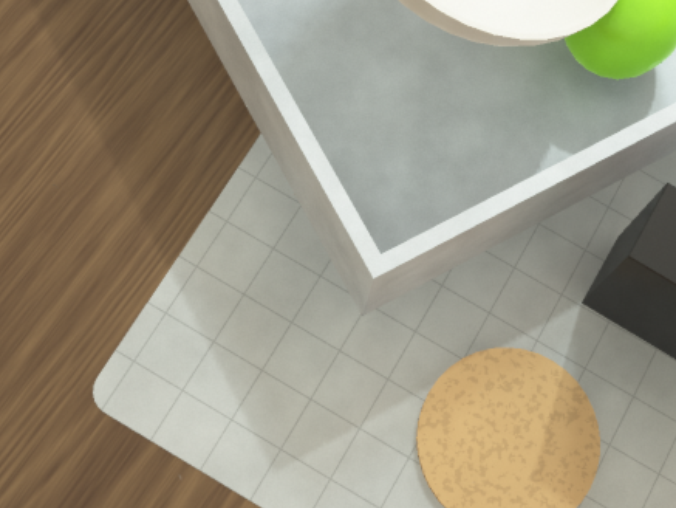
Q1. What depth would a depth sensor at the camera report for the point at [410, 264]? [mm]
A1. 584 mm.

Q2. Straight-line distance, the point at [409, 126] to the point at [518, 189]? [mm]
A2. 103 mm.

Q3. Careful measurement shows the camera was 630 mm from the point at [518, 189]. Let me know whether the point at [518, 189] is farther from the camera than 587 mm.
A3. Yep.

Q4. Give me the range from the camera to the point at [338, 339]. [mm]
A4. 687 mm.

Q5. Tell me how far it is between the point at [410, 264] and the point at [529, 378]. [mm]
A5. 107 mm.

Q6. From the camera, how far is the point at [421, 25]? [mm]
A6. 738 mm.

